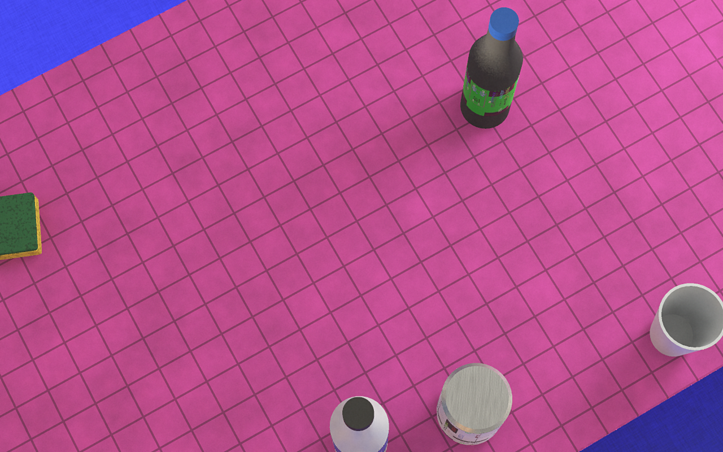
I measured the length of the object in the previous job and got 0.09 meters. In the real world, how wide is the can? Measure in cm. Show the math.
Depth: about 127.9 cm
Endpoints: (441, 392), (507, 416)
Apparent size = sqrt((507 - 441)^2 + (416 - 392)^2) = 70 px
Focal length: about 1230 px
Real size = depth * apparent size / focal length = 127.9 * 70 / 1230 = 7.3 cm
